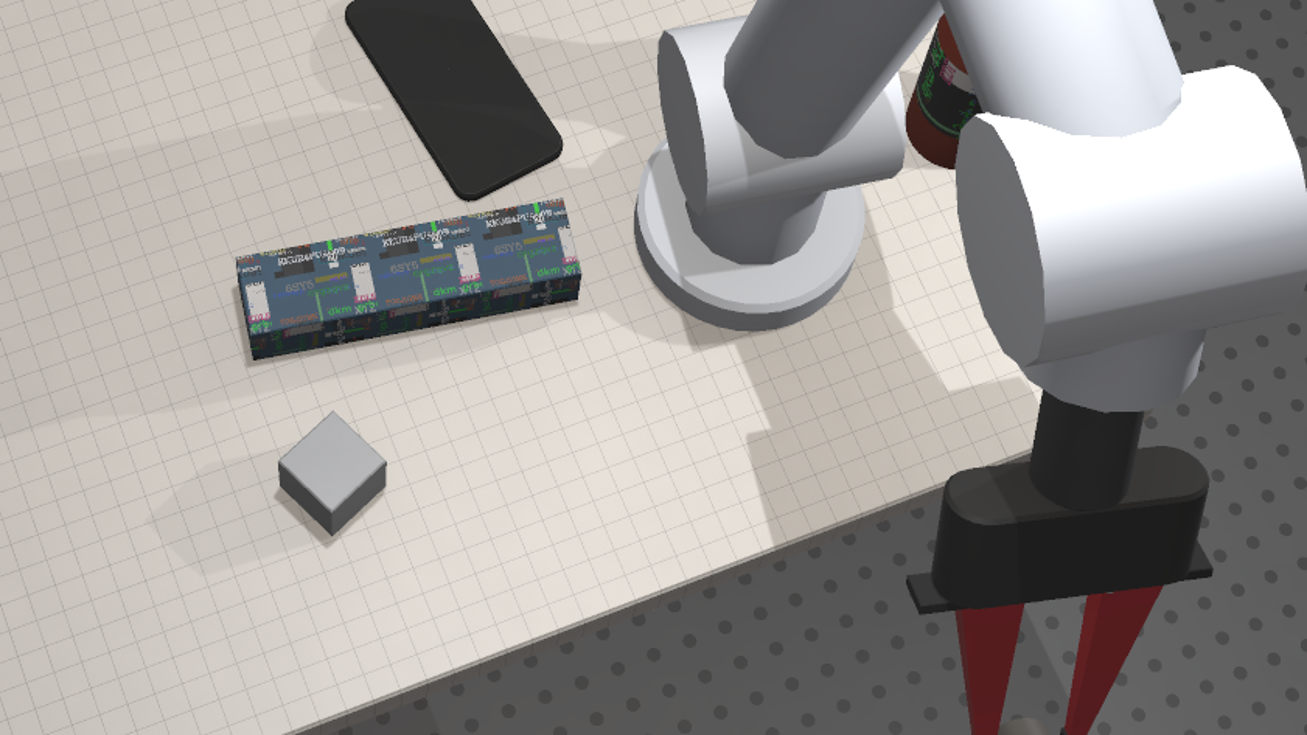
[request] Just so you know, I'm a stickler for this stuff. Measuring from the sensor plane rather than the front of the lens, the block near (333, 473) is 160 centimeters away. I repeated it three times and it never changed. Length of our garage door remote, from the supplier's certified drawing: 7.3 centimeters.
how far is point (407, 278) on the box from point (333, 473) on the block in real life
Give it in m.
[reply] about 0.12 m
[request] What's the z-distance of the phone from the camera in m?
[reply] about 1.75 m
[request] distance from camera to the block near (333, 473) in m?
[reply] 1.6 m
